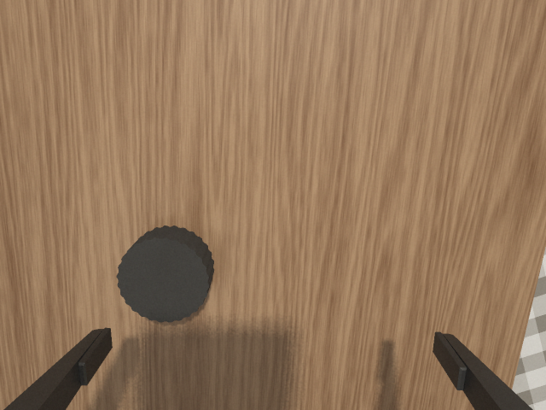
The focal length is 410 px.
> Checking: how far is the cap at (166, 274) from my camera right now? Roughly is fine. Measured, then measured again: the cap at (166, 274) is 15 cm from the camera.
The cap at (166, 274) sits 15 cm from the camera.
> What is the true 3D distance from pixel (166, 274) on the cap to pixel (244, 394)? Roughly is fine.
The segment joining pixel (166, 274) on the cap and pixel (244, 394) has a length of 7 cm.
